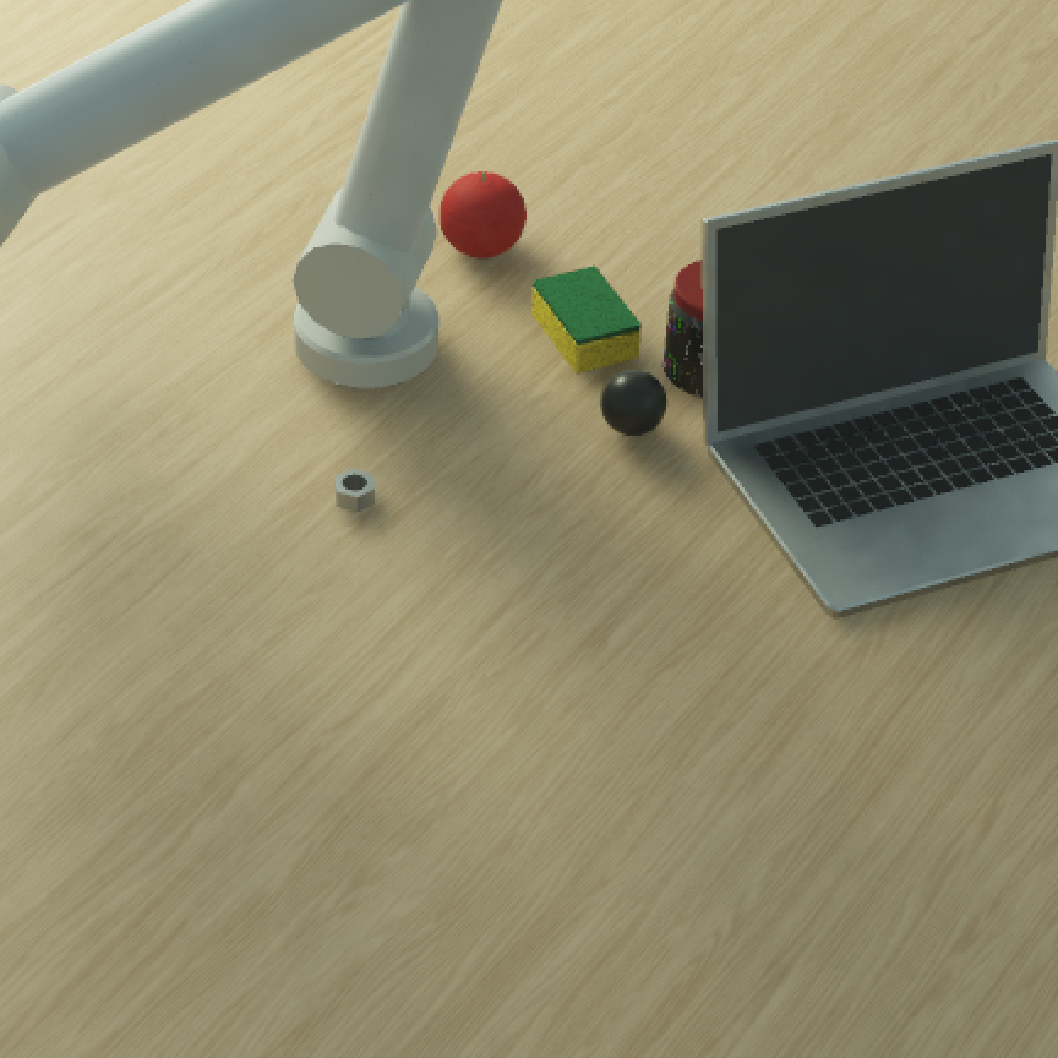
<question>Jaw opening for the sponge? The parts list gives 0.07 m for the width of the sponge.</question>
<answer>I'll go with the given 0.07 m.</answer>
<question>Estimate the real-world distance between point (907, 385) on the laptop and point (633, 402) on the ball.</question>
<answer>I get 0.25 m.</answer>
